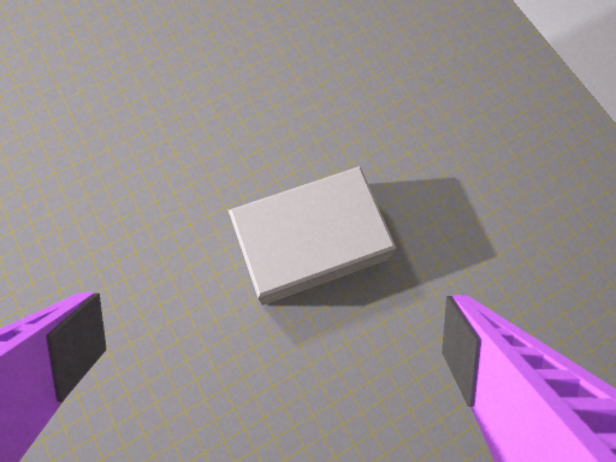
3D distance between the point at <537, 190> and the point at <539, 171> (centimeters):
1
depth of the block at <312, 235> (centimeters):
18
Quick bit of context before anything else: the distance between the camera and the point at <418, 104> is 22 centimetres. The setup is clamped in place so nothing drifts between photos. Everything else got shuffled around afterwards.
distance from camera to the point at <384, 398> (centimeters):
18
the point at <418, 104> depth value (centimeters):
22
